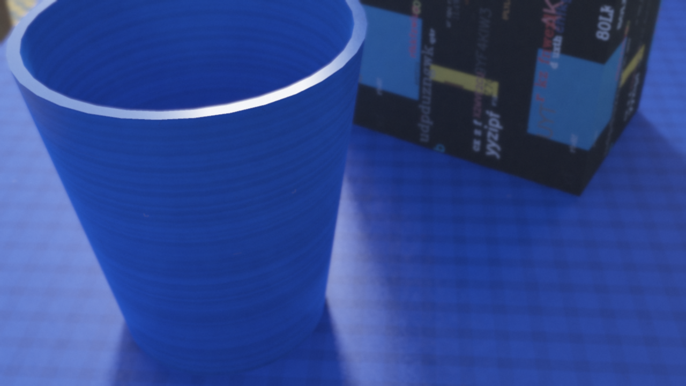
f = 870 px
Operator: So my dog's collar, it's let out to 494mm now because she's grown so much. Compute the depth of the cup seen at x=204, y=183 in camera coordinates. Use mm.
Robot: 181mm
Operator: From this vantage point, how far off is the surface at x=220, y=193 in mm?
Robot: 185mm
